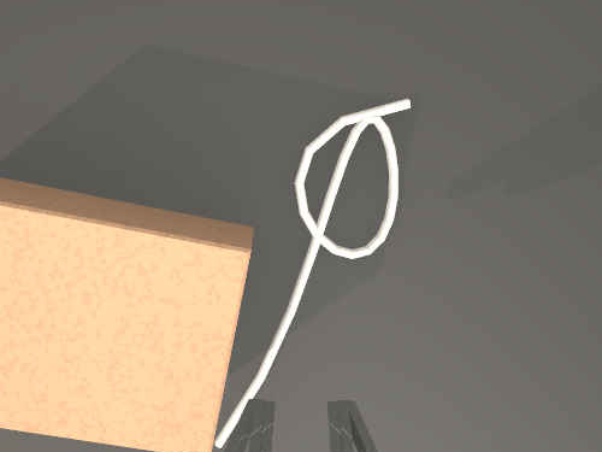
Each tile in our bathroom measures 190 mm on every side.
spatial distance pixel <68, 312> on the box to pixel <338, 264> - 83 mm
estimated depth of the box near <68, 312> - 103 mm
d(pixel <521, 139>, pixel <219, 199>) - 100 mm
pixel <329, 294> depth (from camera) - 155 mm
